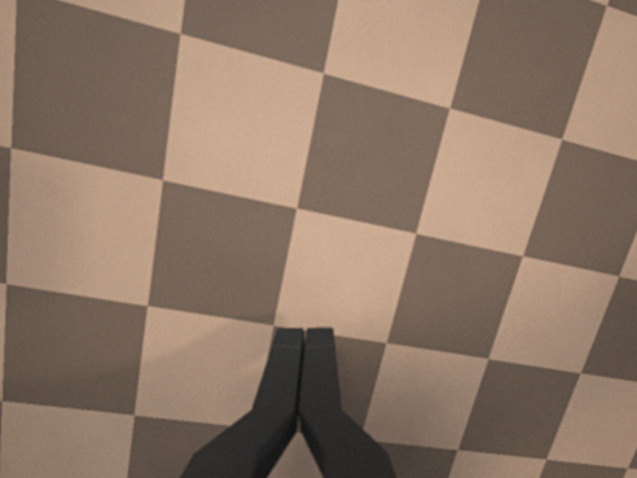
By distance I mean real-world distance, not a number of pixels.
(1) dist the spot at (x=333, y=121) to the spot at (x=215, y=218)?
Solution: Approximately 5.1 cm.
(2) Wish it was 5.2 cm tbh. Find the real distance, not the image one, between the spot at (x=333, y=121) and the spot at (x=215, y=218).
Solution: Approximately 5.1 cm.
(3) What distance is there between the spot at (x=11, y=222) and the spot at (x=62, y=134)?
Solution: Approximately 3.3 cm.
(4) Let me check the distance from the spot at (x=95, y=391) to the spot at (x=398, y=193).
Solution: Approximately 13 cm.
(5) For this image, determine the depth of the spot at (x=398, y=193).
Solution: Approximately 11.4 cm.
